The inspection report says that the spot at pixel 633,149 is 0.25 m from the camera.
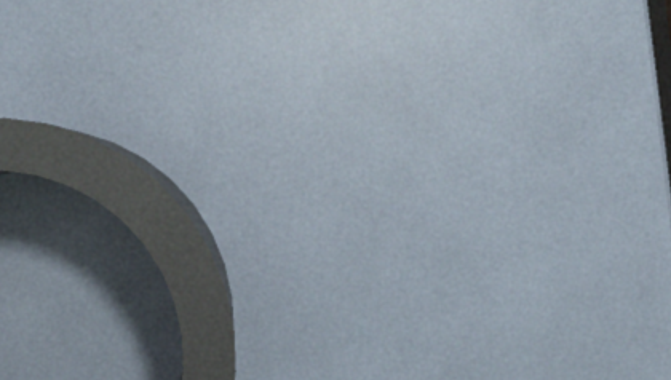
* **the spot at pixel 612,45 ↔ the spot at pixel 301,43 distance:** 0.077 m
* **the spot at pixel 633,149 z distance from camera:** 0.25 m
